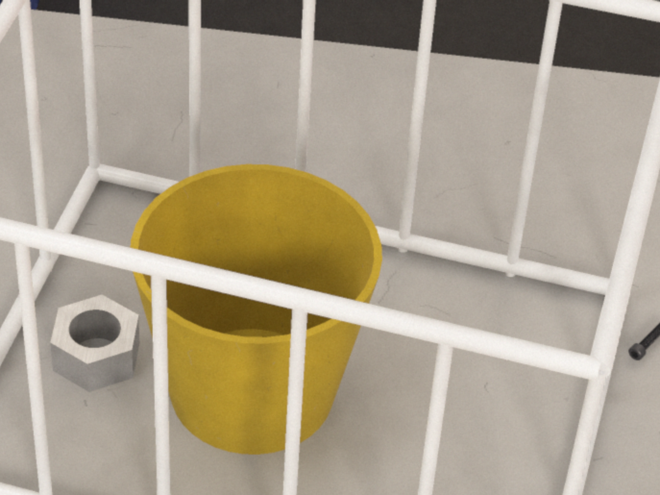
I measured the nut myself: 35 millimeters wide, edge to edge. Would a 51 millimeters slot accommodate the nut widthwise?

yes

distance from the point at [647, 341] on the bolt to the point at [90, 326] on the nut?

228 millimeters

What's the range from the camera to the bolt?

786 millimeters

